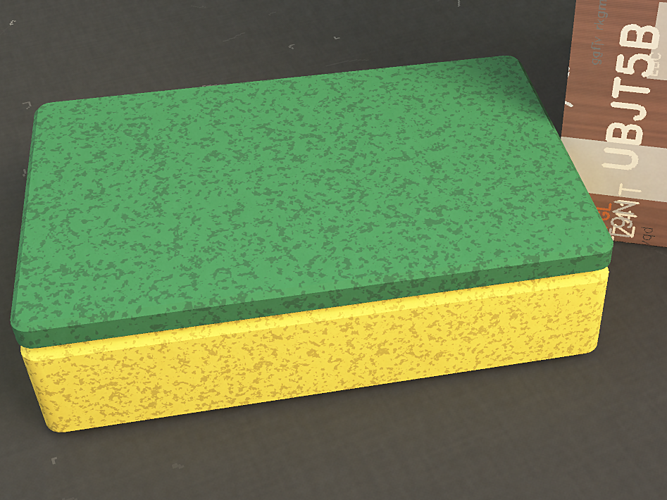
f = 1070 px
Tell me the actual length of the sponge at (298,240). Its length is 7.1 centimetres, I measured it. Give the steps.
Physical span ≈ 7.1 cm (given)
So the length is 7.1 cm.
